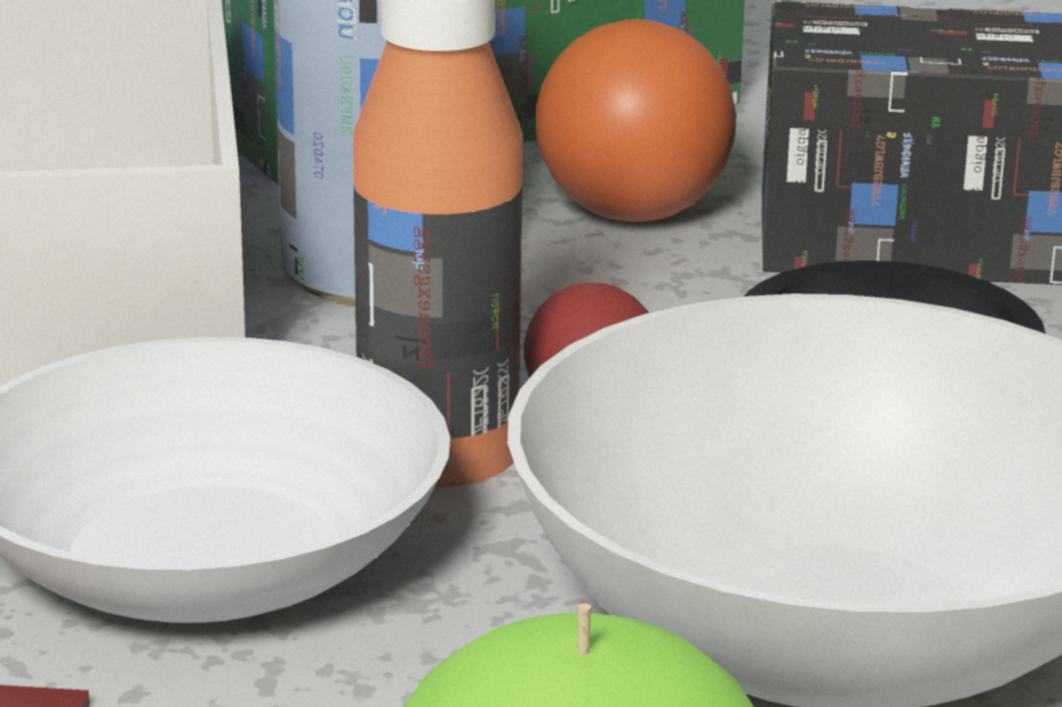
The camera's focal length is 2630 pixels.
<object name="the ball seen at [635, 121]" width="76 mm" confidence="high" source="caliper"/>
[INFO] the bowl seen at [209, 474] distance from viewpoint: 815 mm
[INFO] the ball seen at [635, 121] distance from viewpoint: 980 mm
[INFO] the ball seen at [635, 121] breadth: 76 mm
